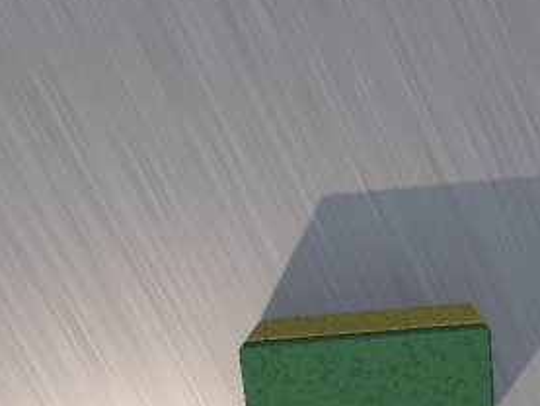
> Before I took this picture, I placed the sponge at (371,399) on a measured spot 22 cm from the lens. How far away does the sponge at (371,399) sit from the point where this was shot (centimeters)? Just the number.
22
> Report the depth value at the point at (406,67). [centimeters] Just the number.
25.1
